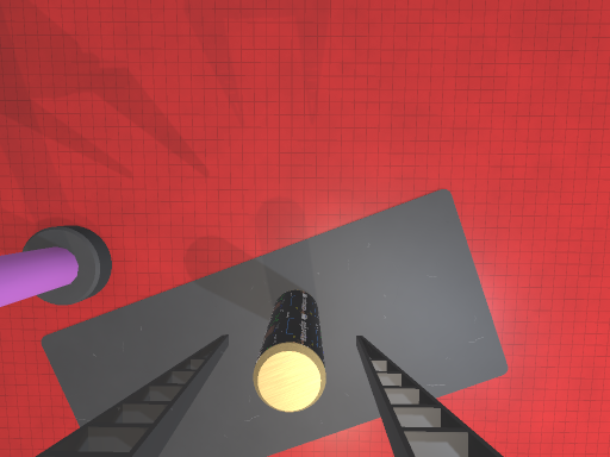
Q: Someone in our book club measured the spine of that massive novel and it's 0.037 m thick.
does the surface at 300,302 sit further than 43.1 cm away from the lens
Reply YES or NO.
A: NO.
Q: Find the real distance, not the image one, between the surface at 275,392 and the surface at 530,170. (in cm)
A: 35.7 cm.
